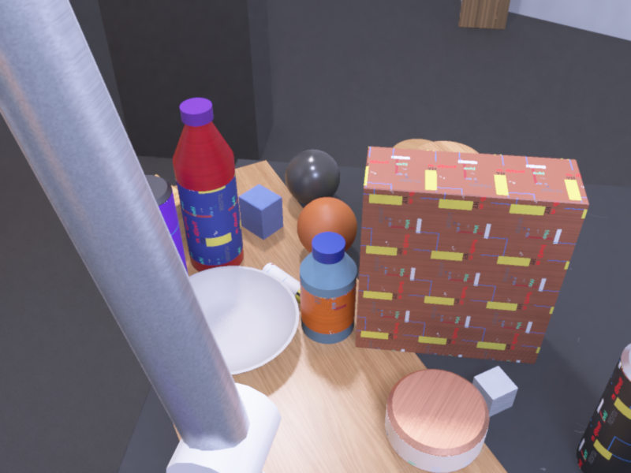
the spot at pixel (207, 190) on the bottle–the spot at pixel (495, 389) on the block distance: 32.5 centimetres
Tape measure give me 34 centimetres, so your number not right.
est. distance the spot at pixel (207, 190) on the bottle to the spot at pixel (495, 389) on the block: 34 centimetres
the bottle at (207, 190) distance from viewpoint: 67.5 centimetres
